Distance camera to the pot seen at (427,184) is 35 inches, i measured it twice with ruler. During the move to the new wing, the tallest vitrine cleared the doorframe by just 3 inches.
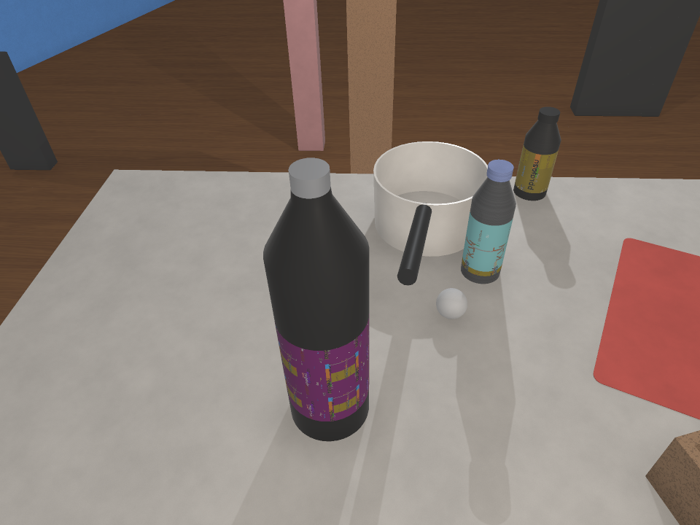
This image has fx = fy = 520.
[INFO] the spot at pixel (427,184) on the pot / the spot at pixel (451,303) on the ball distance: 12 inches
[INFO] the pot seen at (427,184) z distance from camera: 35 inches
